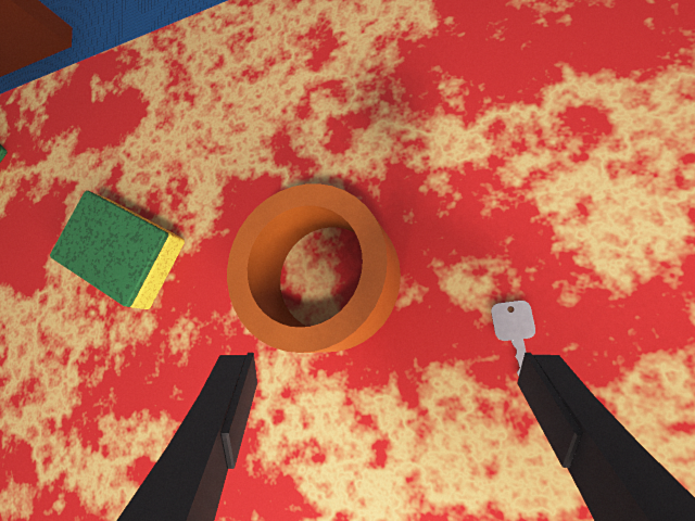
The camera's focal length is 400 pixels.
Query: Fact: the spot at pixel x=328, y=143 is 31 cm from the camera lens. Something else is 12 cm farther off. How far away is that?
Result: 43 cm
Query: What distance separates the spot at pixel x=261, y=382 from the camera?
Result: 28.5 cm
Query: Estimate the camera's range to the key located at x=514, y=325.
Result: 24.2 cm
